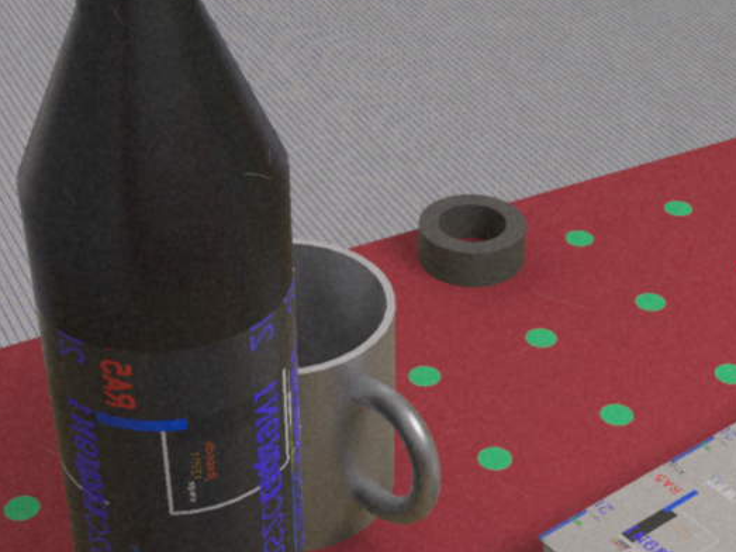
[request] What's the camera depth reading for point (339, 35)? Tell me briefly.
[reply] I'd say 2.824 m.
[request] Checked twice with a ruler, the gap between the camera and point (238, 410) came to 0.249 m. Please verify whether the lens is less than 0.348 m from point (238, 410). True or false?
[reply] true
